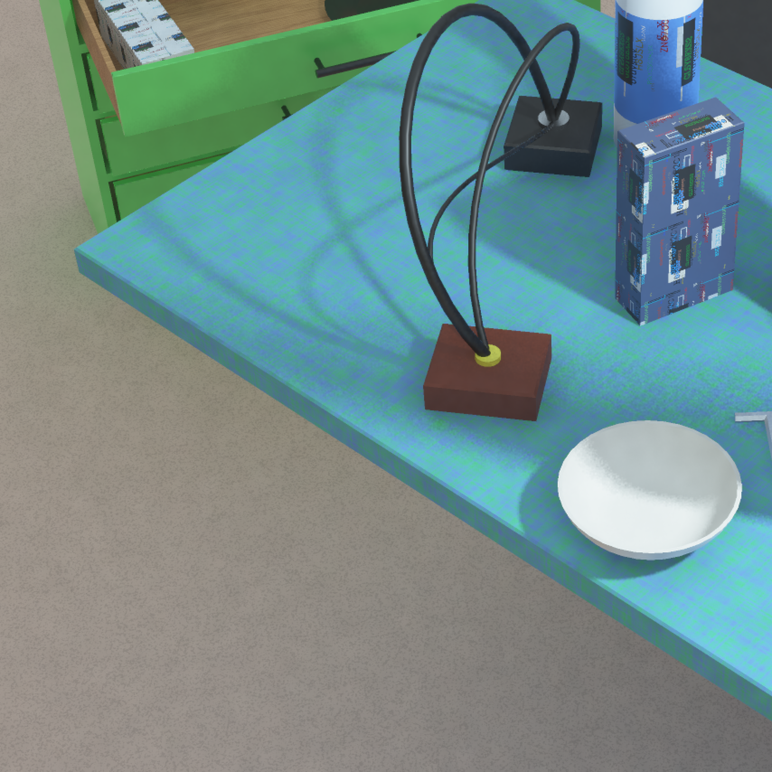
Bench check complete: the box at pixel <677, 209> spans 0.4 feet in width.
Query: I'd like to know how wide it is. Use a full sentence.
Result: The box at pixel <677, 209> measures 0.4 feet across.
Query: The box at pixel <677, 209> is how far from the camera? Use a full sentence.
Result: The box at pixel <677, 209> is at a depth of 5.9 feet.
